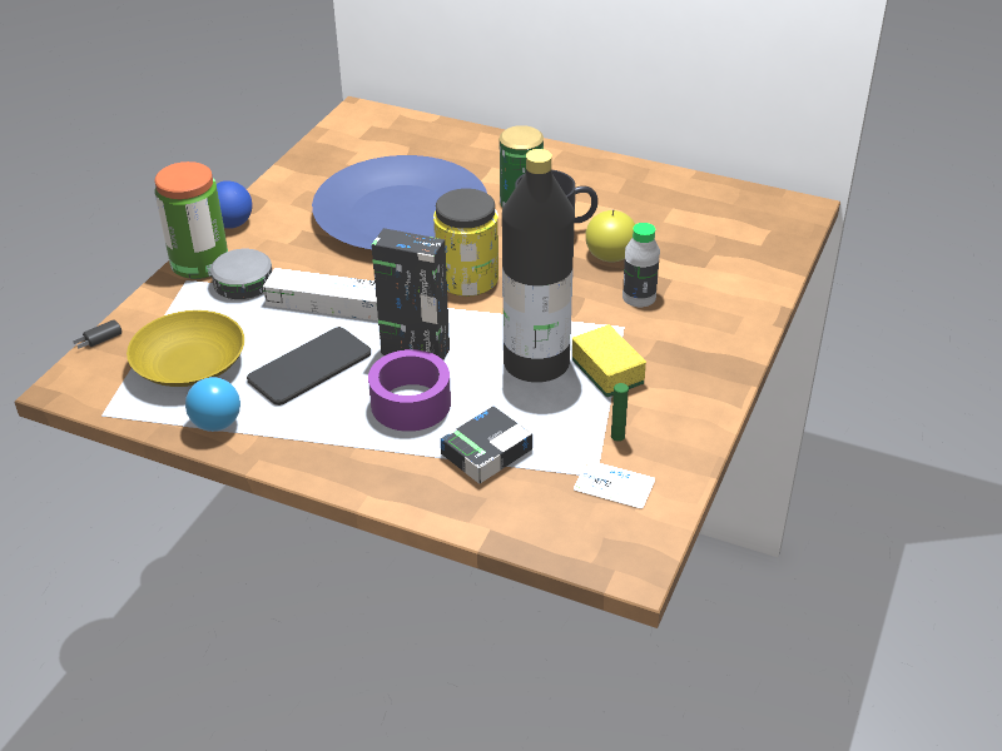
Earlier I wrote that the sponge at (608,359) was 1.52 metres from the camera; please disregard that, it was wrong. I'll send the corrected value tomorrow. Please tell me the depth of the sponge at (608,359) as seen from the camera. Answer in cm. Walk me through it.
Real size ≈ 6.8 cm
Endpoints: (588, 378), (627, 342)
Size in pixels = √((627 - 588)² + (378 - 342)²) = 53 px
Focal length ≈ 1290 px
Depth = focal length × real size / size in pixels = 1290 × 6.8 / 53 = 165.5 cm
